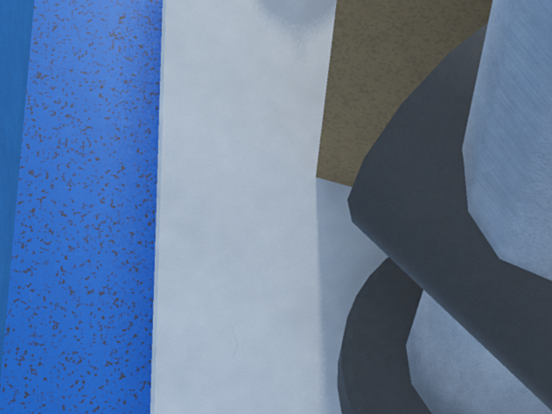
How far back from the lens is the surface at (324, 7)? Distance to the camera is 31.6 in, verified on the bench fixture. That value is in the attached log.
31.6 in
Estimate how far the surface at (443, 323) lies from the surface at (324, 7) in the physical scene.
11.8 in
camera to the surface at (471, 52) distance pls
19.1 in
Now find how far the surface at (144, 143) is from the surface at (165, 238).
37.4 in
